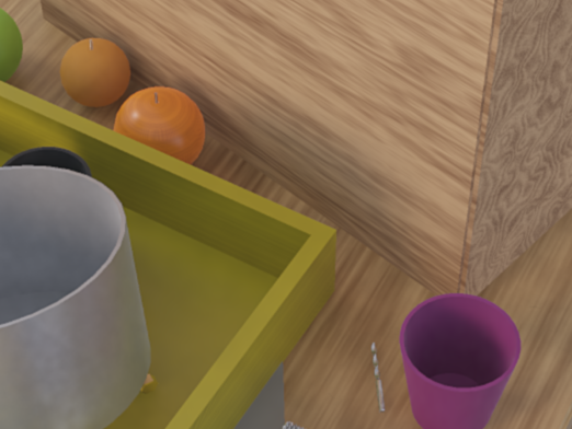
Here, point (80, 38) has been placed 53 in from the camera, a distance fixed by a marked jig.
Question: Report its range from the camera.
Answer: 53 in

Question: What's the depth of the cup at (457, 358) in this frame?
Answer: 43.6 in

